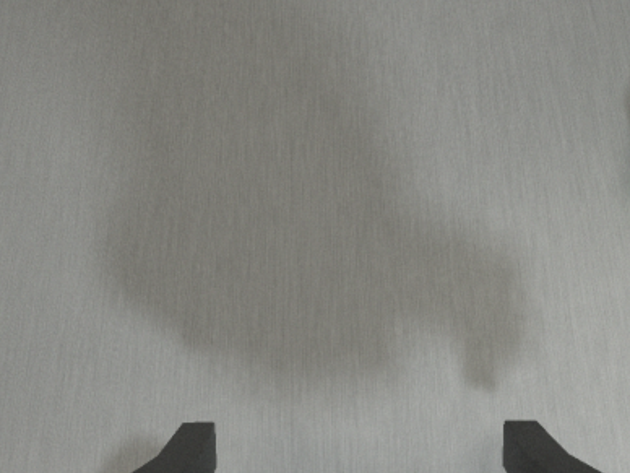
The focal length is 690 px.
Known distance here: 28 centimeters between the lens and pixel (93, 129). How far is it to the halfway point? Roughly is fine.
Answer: 14 centimeters
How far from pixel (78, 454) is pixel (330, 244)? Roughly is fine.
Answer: 11 centimeters
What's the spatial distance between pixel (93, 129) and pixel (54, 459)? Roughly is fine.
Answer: 13 centimeters
